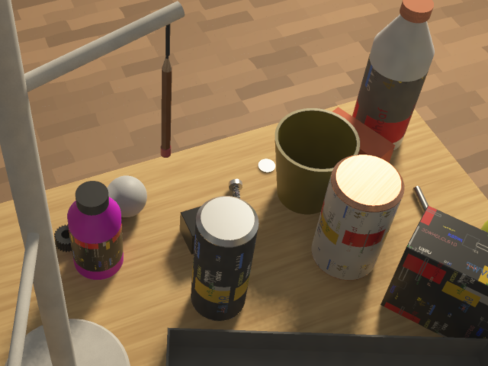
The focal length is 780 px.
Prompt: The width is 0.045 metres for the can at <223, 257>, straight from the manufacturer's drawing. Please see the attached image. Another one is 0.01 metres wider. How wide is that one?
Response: 0.055 metres

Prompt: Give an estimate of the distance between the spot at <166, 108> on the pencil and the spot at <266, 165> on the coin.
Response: ~0.346 metres

